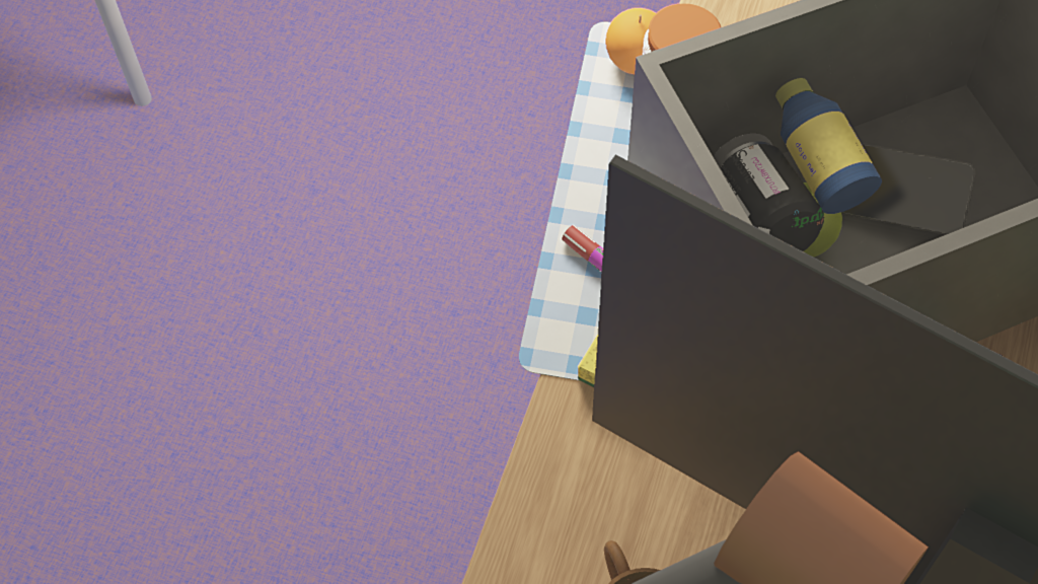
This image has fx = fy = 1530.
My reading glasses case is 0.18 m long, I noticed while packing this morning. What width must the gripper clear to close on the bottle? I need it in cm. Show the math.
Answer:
Distance from the camera ≈ 128.5 cm
Edges: (794, 159), (851, 127)
Span in the image = √((851 - 794)² + (159 - 127)²) = 65 px
Actual span = distance from the camera · span in the image / focal length = 128.5 · 65 / 1530 = 5.5 cm
